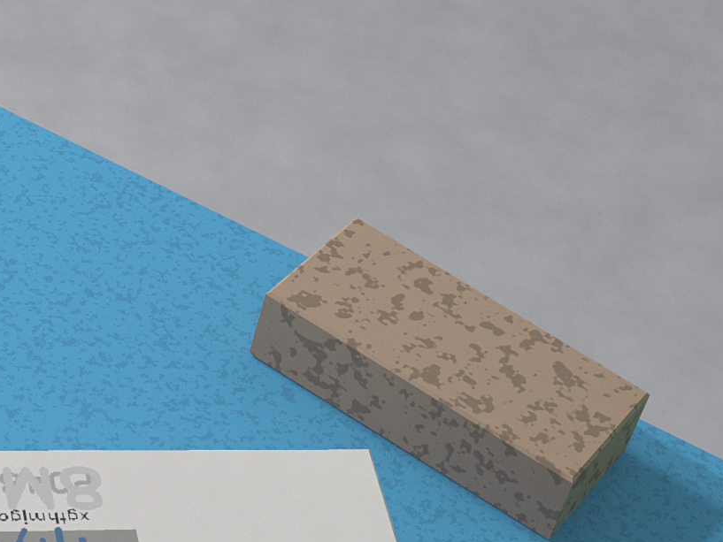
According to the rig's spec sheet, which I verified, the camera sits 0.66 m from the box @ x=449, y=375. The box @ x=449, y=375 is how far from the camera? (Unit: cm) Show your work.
Distance ≈ 66.0 cm (your figure)
Answer: 66.0 cm
